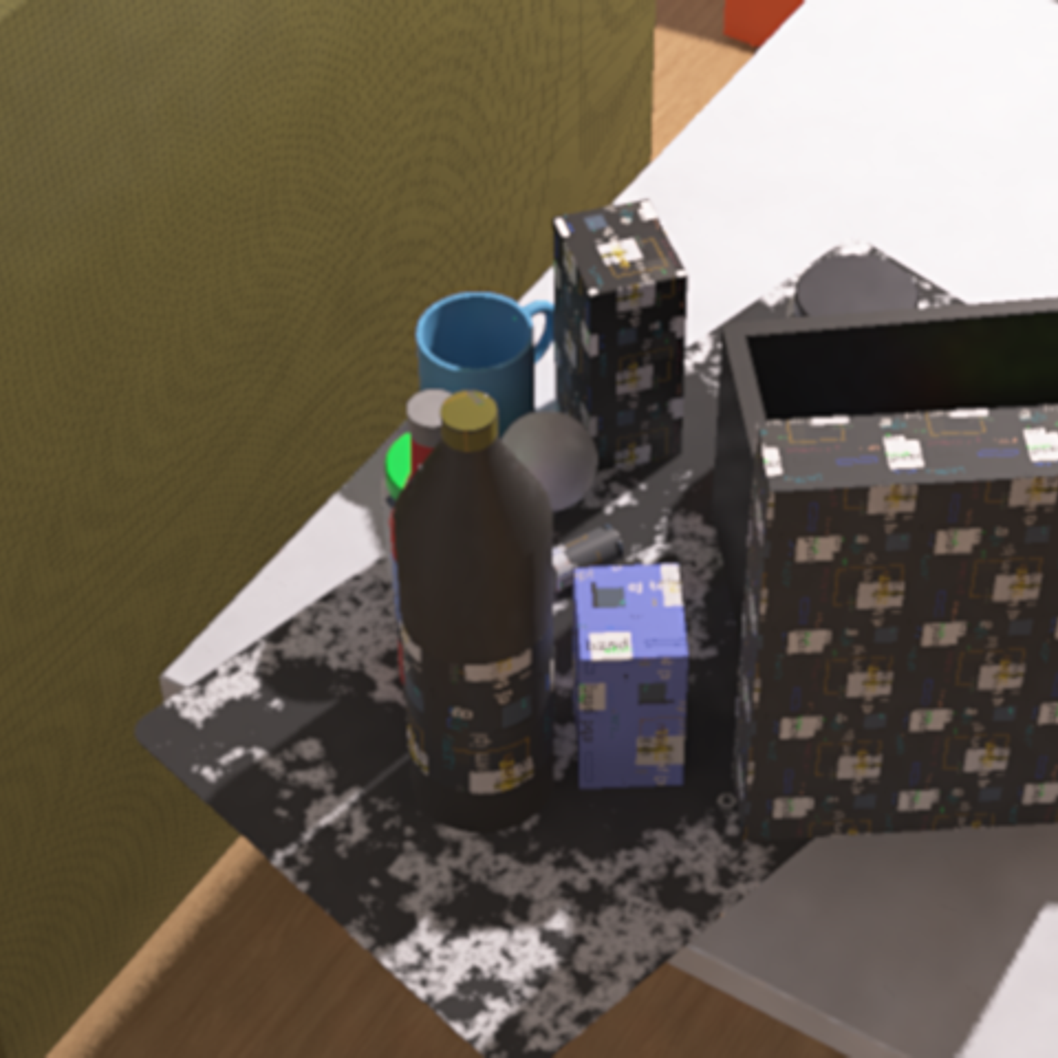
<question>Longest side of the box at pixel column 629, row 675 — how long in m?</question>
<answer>0.14 m</answer>
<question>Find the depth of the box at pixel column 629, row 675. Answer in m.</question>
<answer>1.55 m</answer>
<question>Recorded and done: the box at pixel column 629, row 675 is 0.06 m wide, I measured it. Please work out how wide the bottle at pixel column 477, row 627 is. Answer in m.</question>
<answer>0.08 m</answer>
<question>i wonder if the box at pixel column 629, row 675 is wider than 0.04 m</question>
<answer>yes</answer>
